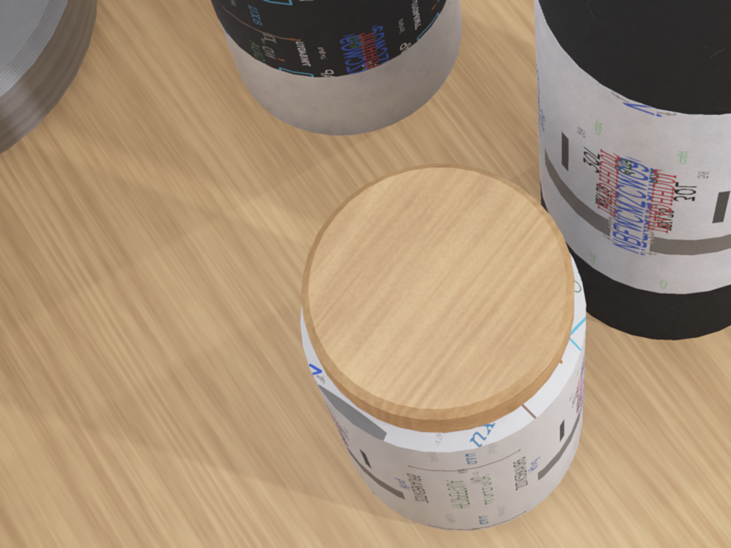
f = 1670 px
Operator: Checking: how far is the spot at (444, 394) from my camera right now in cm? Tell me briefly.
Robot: 38.2 centimetres or so.
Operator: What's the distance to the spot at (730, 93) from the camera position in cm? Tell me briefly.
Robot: Maybe 34.9 centimetres.
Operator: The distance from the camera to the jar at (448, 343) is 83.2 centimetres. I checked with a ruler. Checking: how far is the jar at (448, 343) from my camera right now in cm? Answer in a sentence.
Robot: That's 83.2 centimetres.
